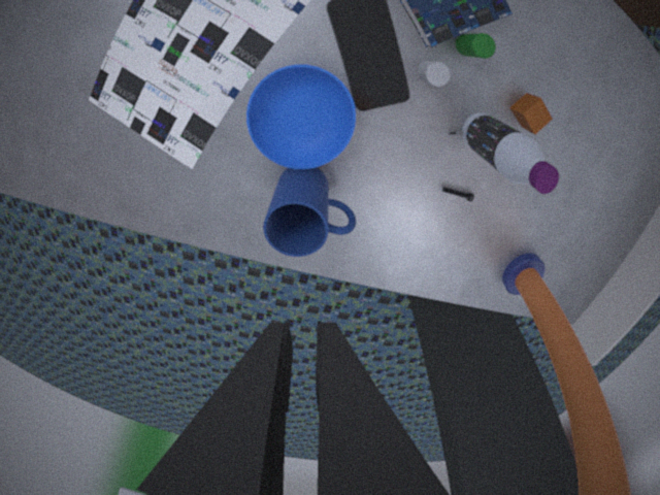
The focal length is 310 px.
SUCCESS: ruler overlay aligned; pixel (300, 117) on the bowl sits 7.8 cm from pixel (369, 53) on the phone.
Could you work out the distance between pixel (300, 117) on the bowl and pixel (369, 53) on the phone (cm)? 7.8 cm, as you mentioned.
